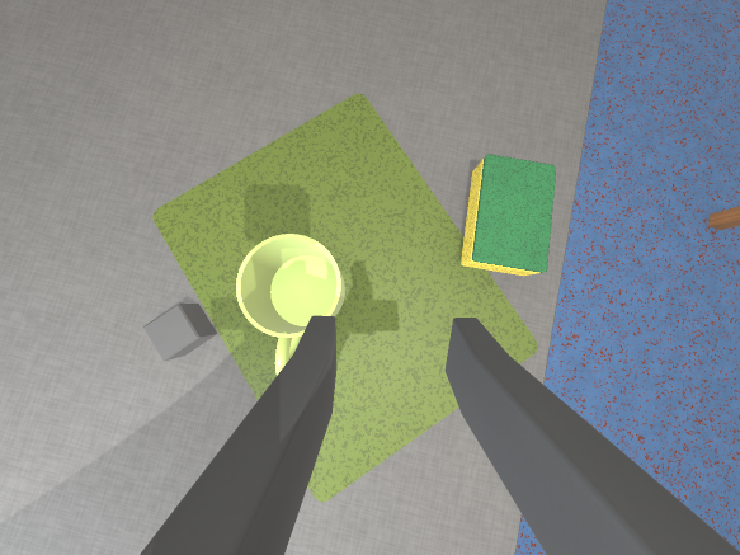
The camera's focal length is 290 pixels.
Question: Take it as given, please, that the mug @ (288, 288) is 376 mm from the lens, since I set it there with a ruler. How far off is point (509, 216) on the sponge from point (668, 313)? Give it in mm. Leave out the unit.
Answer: 1821

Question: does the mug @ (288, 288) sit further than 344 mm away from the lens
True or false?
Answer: True.

